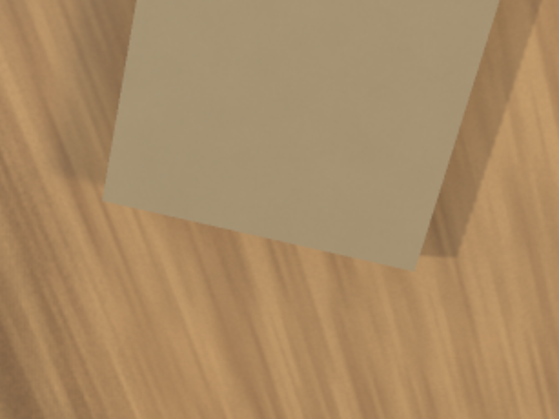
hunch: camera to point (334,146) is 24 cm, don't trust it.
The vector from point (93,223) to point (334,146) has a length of 5.2 cm.
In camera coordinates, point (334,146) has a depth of 18.5 cm.
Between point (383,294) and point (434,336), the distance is 1.4 cm.
